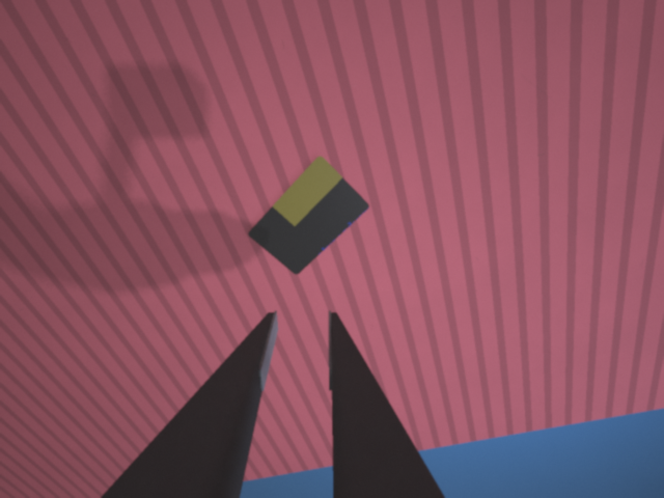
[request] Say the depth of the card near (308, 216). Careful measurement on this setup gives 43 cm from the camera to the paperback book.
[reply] 22 cm
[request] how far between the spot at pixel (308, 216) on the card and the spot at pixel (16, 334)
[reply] 31 cm
